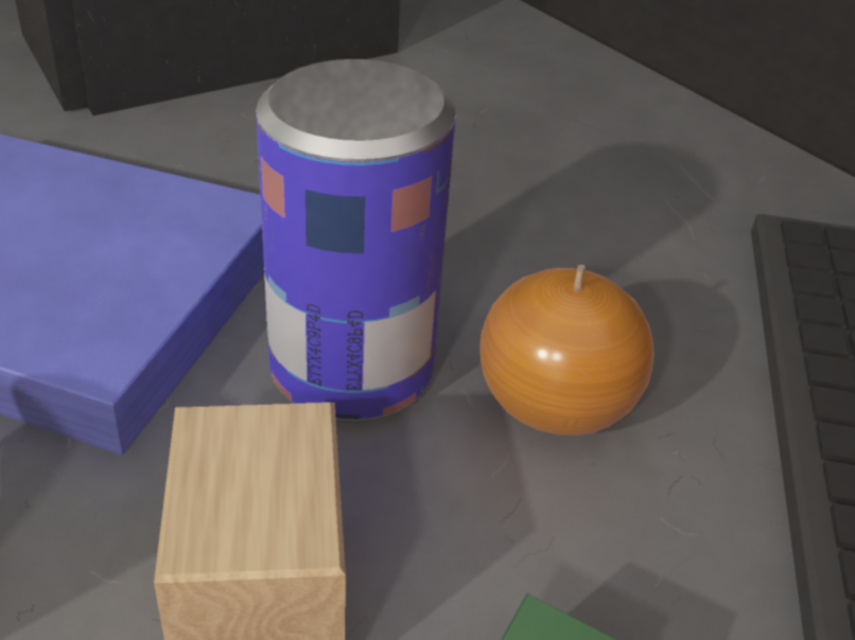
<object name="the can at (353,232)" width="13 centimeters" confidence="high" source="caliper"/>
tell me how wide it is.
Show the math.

Actual span ≈ 13.0 cm (as stated)
Answer: 13.0 cm
